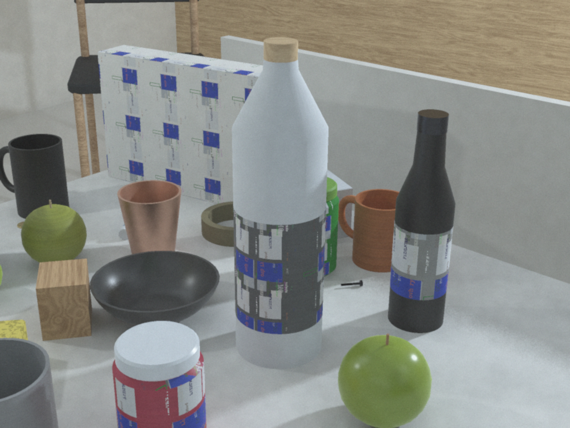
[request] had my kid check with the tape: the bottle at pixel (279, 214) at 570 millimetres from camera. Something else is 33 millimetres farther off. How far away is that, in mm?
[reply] 603
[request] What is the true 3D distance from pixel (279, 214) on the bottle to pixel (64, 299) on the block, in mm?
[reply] 205
